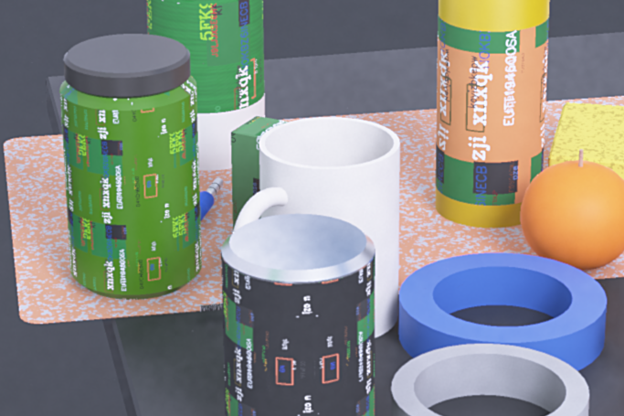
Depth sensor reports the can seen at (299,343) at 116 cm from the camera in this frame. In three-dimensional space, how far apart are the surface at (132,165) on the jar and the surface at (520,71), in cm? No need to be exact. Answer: 29 cm.
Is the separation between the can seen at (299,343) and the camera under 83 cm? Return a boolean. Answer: False
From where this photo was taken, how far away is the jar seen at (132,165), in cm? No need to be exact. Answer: 136 cm.
